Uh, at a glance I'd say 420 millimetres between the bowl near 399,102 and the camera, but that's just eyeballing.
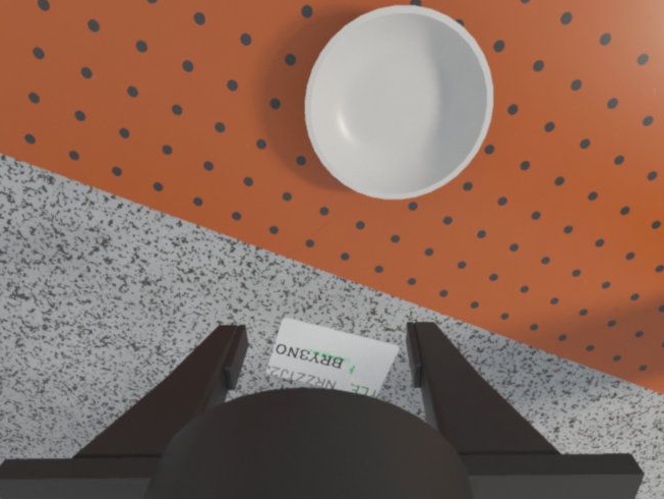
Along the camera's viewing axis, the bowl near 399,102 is 246 millimetres out.
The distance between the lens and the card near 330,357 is 335 millimetres.
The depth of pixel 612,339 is 323 millimetres.
